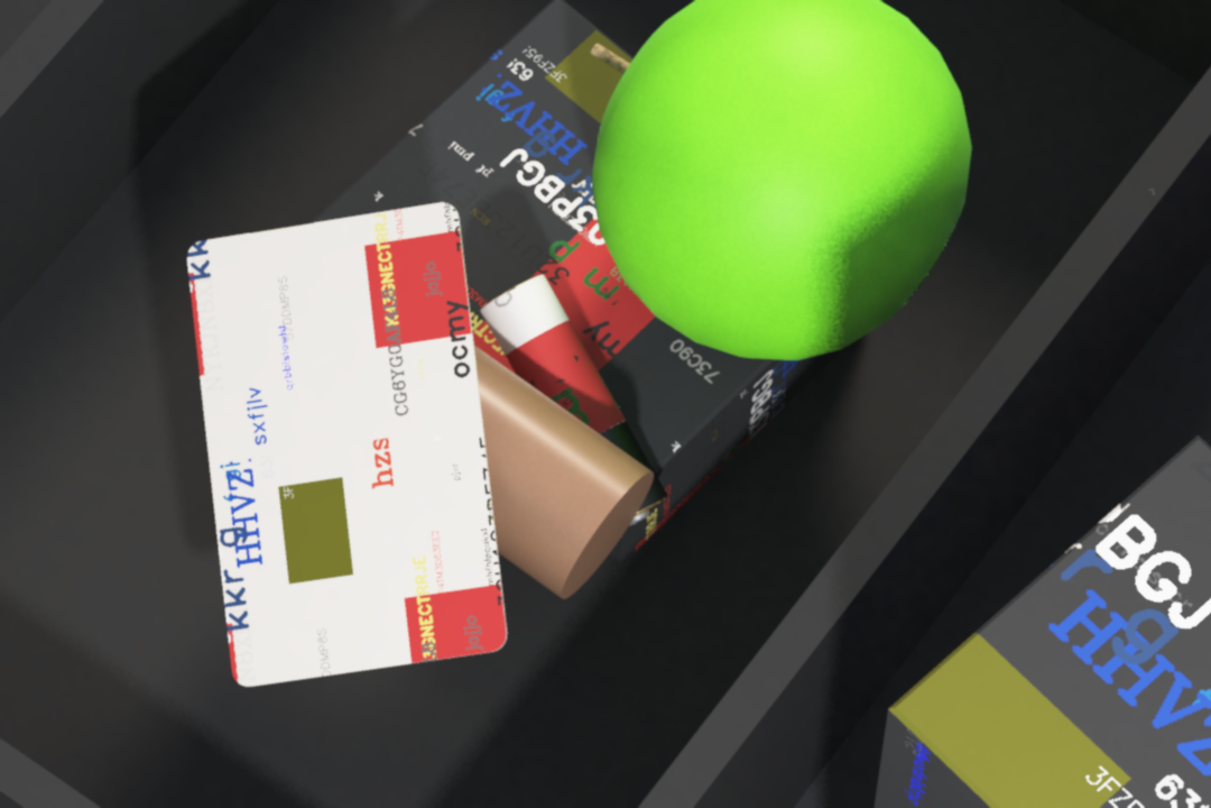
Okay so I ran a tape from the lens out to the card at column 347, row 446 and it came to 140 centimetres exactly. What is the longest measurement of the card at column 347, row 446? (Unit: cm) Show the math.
Distance = 140.0 cm, as given
Edge pixels: (320, 222), (371, 668)
Apparent size = √((371 - 320)² + (668 - 222)²) = 449 px
Focal length ≈ 5660 px
Real size = distance · apparent size / focal length = 140.0 · 449 / 5660 = 11.1 cm
